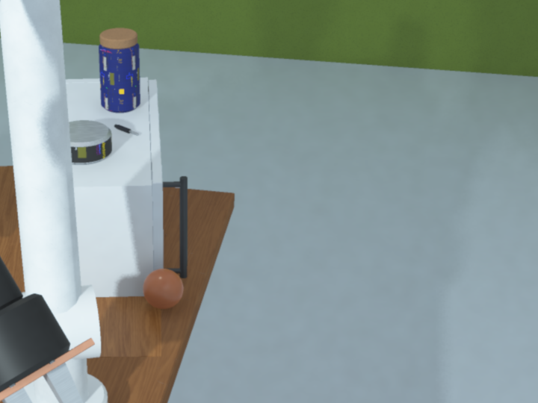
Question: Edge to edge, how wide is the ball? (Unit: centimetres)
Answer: 5 centimeters

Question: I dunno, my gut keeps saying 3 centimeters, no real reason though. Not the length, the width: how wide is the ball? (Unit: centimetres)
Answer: 5 centimeters

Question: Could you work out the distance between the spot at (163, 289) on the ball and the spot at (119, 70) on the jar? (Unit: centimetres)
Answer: 36 centimeters

